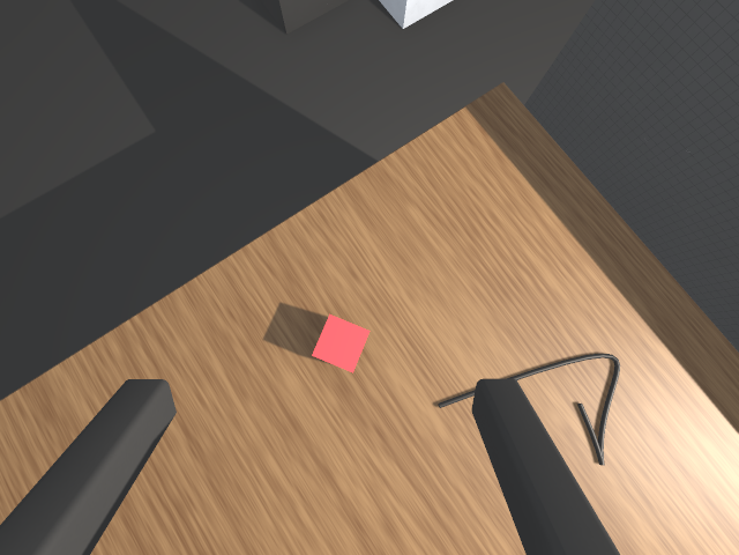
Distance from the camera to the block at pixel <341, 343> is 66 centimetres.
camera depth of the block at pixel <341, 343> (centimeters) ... 66
